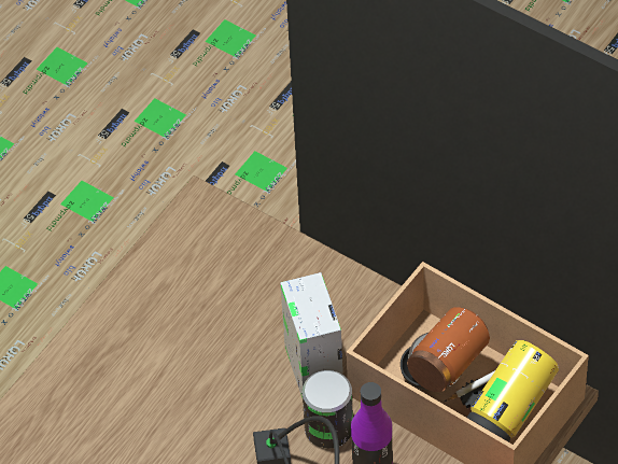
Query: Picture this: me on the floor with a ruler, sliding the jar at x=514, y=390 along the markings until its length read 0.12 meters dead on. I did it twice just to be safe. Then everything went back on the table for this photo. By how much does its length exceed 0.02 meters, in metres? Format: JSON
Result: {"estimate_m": 0.1}
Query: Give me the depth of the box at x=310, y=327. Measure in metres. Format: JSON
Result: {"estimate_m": 3.56}
